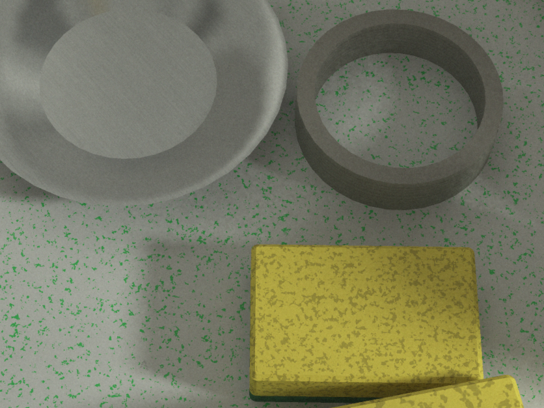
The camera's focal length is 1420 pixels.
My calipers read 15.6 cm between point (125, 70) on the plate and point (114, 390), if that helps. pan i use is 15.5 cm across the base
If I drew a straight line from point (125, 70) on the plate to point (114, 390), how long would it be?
15.6 cm

